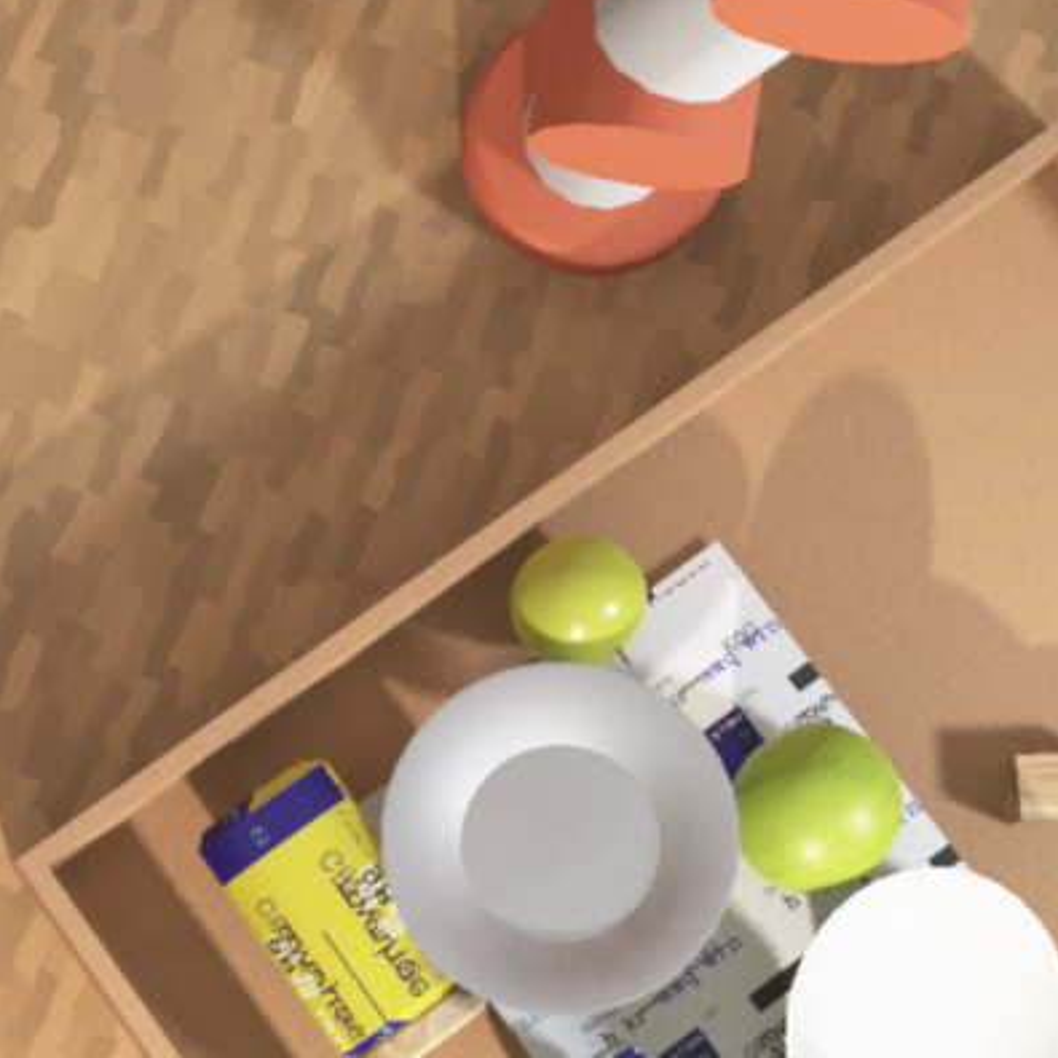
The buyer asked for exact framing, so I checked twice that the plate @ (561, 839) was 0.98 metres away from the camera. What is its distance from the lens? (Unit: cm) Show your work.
Distance ≈ 98.0 cm (as stated)
So the depth is 98.0 cm.
